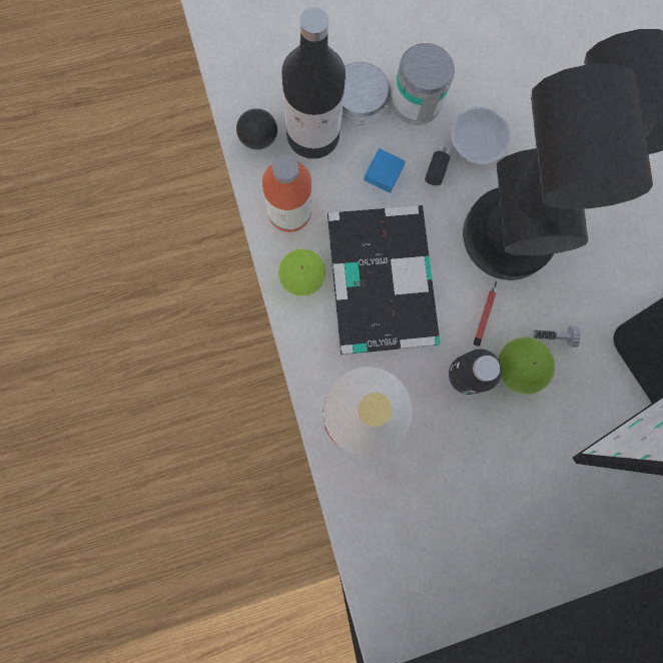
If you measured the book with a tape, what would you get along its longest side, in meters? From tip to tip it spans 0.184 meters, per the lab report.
0.184
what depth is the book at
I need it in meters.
0.945
